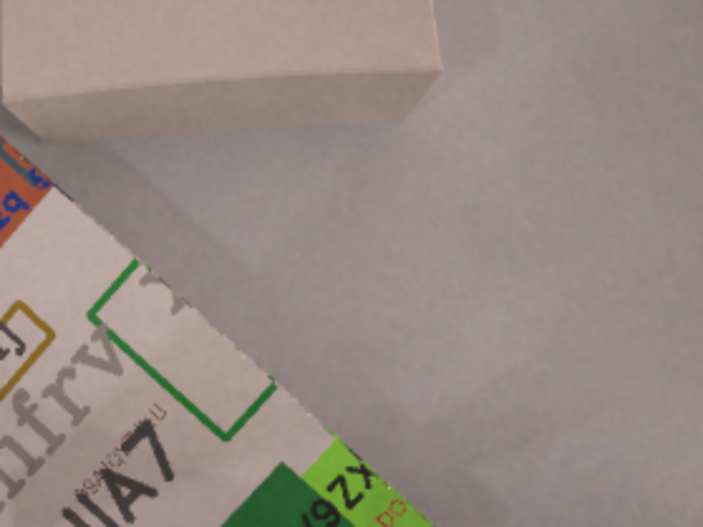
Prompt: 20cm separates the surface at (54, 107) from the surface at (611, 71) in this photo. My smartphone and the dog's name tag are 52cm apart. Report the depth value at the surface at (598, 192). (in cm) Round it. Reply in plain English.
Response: The z-distance from the camera to the surface at (598, 192) is 27cm.

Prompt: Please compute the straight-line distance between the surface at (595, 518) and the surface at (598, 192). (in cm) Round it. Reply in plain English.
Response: Straight-line distance, the surface at (595, 518) to the surface at (598, 192): 12cm.

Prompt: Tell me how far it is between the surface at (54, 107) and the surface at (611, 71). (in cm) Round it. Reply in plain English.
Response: Going straight from the surface at (54, 107) to the surface at (611, 71) covers 20cm.

